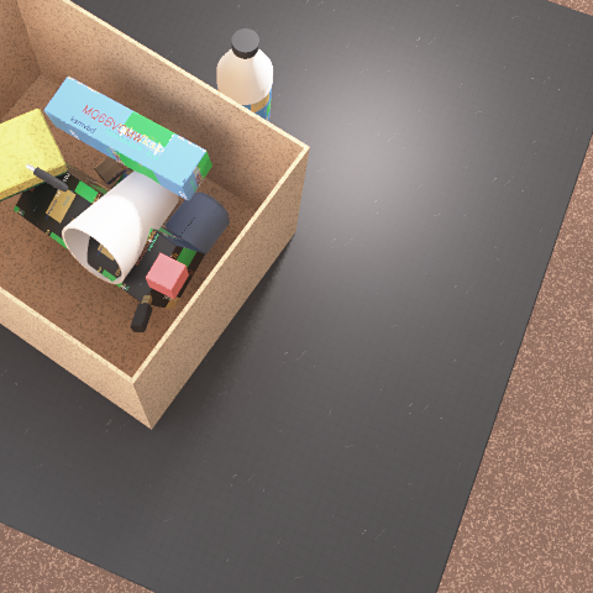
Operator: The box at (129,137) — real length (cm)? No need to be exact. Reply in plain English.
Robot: 19 cm or so.
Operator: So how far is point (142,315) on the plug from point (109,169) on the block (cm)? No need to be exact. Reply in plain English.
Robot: Approximately 23 cm.
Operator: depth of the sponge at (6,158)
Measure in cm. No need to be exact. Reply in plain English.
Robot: Estimated at 103 cm.
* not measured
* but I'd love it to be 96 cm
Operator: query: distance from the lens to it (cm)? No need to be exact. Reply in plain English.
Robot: About 103 cm.
